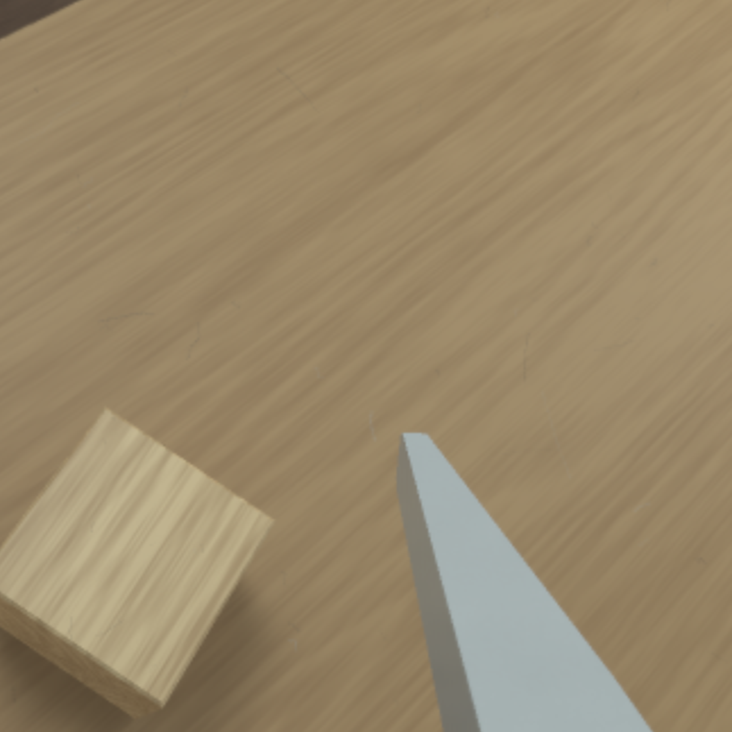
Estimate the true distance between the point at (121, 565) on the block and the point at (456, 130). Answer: 9.4 inches or so.
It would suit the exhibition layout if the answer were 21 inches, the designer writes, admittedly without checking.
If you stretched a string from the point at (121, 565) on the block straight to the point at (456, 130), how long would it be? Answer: Around 9.4 inches, point to point.
